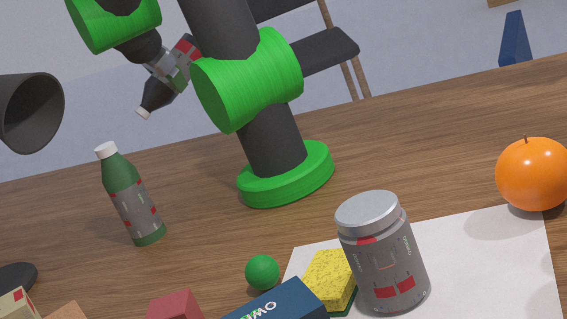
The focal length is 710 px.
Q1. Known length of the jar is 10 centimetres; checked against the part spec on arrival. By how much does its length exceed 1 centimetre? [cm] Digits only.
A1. 9

